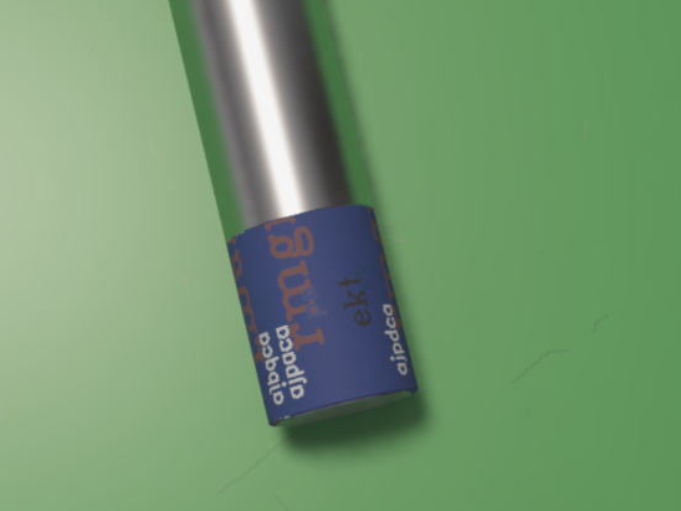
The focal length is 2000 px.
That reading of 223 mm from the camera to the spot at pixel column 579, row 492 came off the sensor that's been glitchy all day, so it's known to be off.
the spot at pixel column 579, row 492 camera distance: 282 mm
